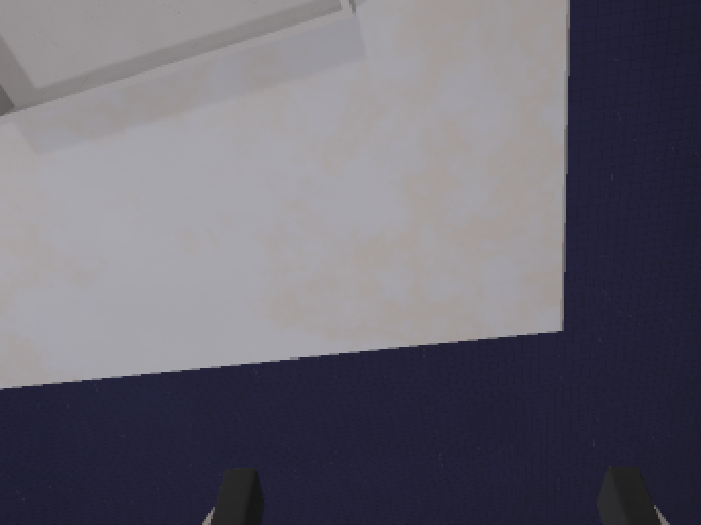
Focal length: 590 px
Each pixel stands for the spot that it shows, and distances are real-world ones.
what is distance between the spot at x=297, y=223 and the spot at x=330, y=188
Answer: 3 cm
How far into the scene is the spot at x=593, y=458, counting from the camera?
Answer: 151.9 cm
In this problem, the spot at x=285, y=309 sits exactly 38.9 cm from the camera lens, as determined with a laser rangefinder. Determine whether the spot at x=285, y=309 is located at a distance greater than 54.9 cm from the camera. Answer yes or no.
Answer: No
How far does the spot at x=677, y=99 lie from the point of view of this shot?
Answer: 101.7 cm
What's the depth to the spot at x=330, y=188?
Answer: 33.6 cm
